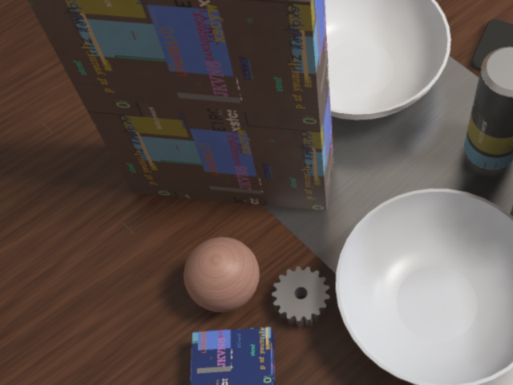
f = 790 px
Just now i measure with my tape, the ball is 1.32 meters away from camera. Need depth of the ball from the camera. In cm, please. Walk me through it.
Depth = 132.0 cm (from the question)
Answer: 132.0 cm
